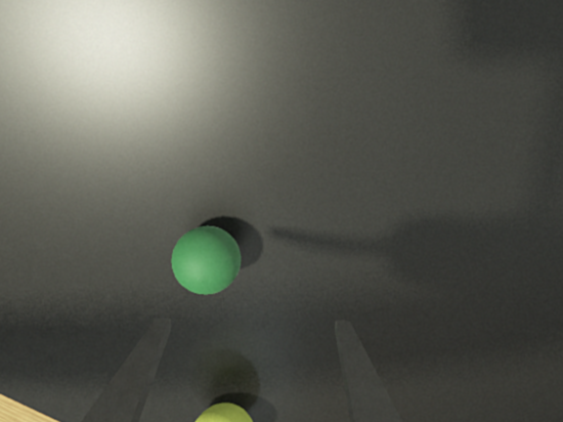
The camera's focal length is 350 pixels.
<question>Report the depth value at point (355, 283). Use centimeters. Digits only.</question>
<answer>25.8</answer>
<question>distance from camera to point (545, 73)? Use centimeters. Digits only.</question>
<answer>19.2</answer>
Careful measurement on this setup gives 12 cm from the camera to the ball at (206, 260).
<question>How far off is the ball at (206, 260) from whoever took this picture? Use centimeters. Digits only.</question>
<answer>12</answer>
